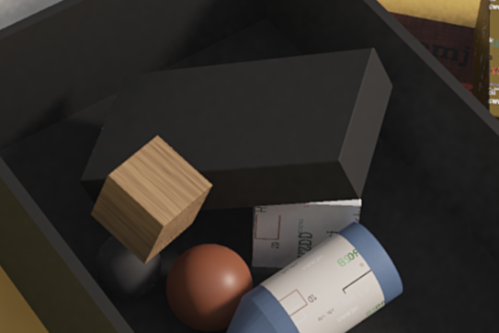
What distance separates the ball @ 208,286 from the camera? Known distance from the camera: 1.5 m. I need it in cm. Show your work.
Distance: about 150.0 cm (from the question)
There's nothing to calculate: the depth is 150.0 cm.
